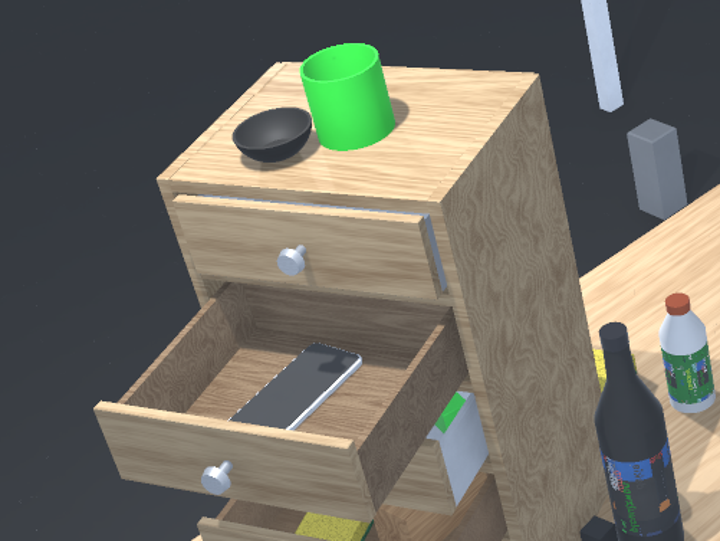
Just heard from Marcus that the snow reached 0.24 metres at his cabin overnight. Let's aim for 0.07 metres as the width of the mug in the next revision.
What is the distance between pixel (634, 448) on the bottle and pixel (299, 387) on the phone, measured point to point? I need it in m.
around 0.37 metres
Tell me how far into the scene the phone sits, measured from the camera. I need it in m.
around 1.65 metres
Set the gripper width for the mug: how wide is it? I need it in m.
around 0.08 metres
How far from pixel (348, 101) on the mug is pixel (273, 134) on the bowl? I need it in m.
around 0.11 metres
